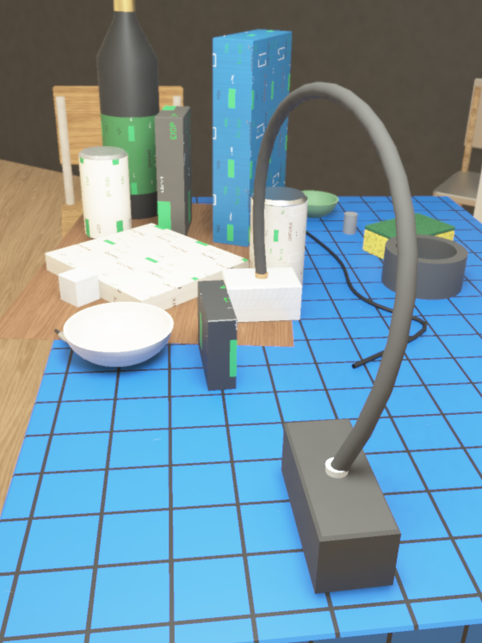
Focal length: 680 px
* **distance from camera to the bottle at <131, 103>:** 38.6 inches.
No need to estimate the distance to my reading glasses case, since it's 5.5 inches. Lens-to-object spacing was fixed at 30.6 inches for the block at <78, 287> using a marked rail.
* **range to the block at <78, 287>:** 30.6 inches.
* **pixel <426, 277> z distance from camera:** 31.9 inches.
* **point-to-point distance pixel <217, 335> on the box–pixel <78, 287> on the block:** 9.4 inches.
